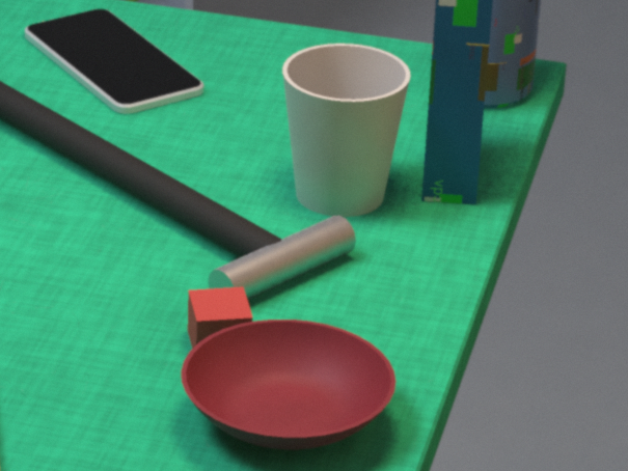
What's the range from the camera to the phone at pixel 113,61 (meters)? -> approx. 2.03 m
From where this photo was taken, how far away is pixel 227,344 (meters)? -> approx. 1.67 m
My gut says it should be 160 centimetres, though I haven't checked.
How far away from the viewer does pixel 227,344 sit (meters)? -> approx. 1.67 m
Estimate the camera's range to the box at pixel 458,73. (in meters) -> approx. 1.83 m
